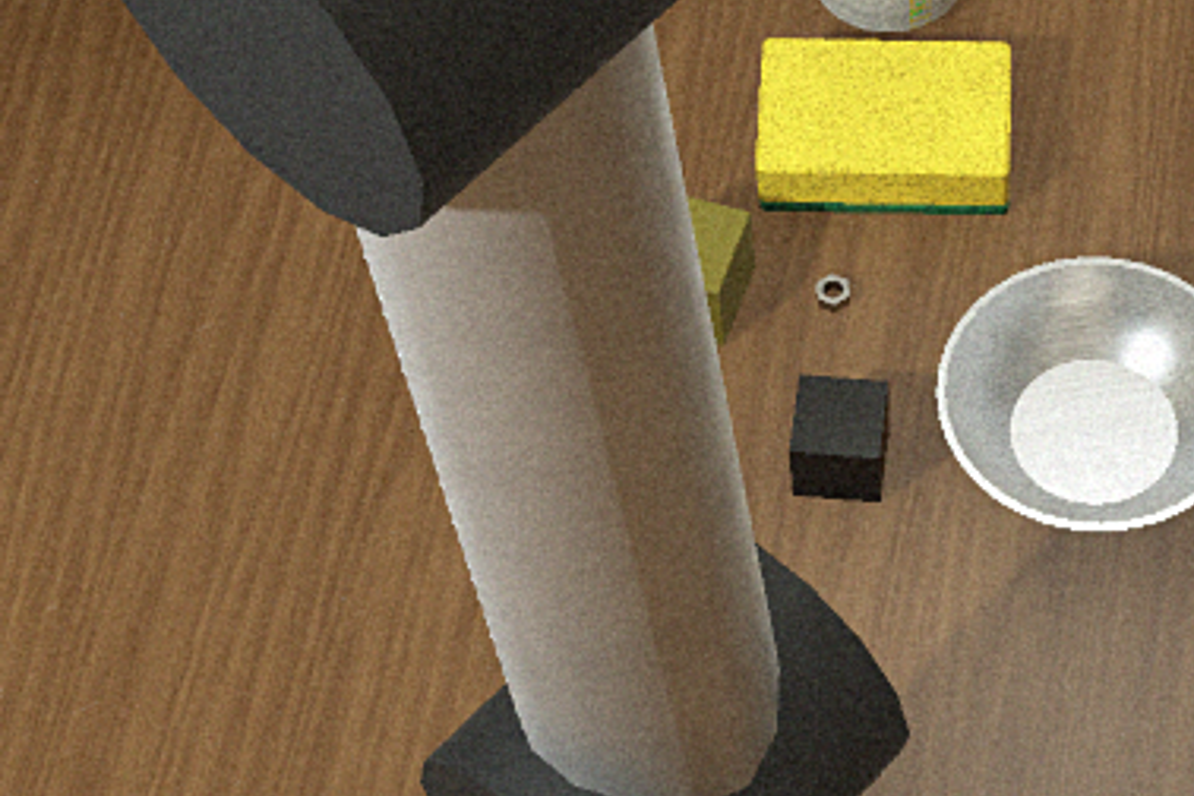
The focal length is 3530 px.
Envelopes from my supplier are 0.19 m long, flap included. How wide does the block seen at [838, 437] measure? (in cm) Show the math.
Distance from the camera ≈ 134.9 cm
Opposite edges: (791, 434), (885, 442)
Size in the image = √((885 − 791)² + (442 − 434)²) = 94 px
Real size = distance from the camera × size in the image ÷ focal length = 134.9 × 94 ÷ 3530 = 3.6 cm
